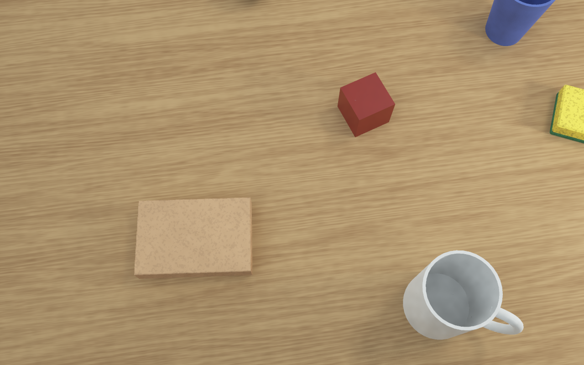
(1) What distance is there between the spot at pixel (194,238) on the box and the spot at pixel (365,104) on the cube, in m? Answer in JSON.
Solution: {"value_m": 0.245}
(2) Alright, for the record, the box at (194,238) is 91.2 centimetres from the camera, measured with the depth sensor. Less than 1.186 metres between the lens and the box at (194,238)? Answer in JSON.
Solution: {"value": true}
